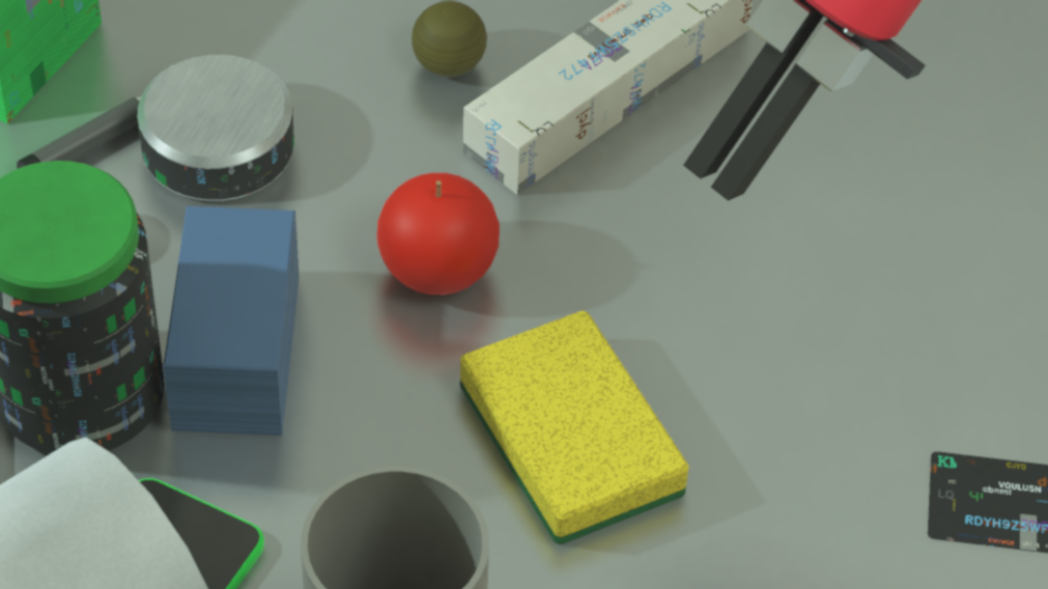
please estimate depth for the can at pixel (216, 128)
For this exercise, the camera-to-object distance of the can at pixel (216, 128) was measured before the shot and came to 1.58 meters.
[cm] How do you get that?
Depth = 158.0 cm (as stated)
So the depth is 158.0 cm.
